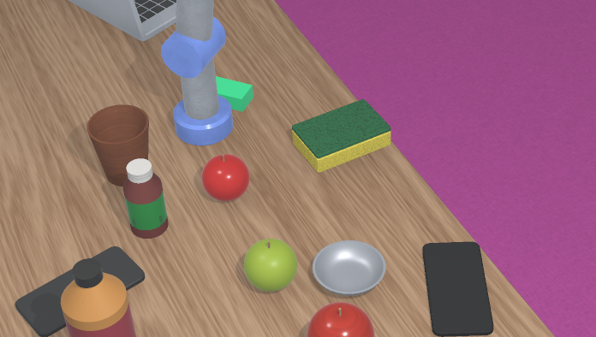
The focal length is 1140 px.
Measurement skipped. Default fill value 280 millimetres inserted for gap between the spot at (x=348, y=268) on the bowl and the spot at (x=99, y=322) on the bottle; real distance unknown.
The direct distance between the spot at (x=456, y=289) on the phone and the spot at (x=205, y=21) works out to 452 millimetres.
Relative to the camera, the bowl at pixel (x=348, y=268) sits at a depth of 1348 millimetres.
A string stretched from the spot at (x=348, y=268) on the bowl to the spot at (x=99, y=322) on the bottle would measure 317 millimetres.
